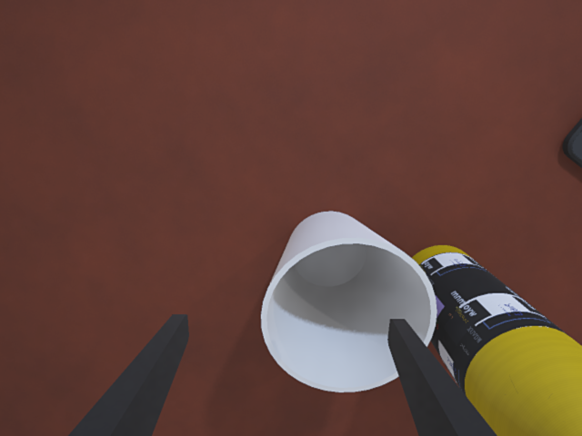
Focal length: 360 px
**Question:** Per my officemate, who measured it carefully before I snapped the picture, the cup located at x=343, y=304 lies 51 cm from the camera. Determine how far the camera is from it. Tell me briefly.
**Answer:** The answer is 51 cm.

